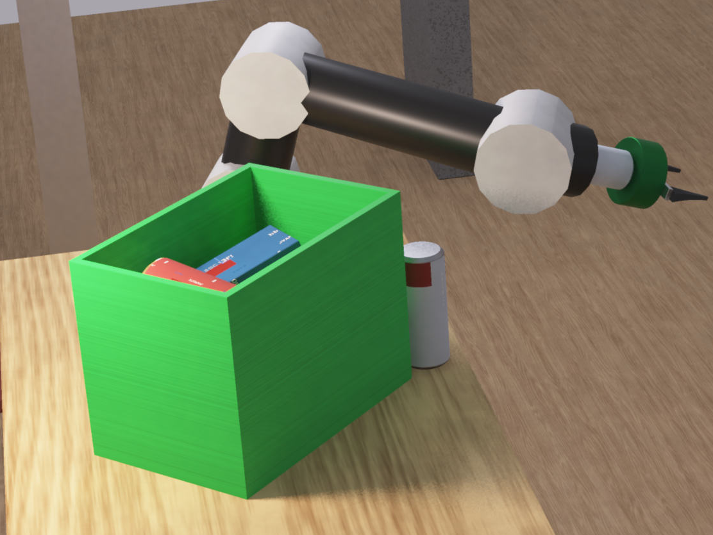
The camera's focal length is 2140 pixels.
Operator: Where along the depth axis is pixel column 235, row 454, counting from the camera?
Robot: Approx. 6.9 feet
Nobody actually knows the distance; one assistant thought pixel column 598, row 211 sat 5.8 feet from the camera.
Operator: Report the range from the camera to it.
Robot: Approx. 16.6 feet
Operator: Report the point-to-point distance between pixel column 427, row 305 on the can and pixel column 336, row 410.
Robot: Approx. 0.6 feet
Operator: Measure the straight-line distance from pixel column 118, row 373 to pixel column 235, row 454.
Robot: Approx. 0.5 feet
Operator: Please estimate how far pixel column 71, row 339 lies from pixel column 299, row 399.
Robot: Approx. 1.4 feet
